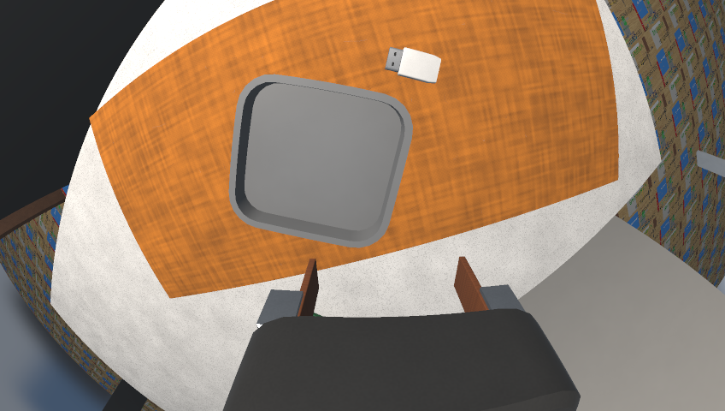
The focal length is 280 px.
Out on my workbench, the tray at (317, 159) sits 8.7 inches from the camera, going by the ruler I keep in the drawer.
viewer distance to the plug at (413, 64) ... 7.5 inches
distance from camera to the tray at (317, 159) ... 8.7 inches
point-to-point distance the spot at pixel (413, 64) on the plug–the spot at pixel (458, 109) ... 2 inches
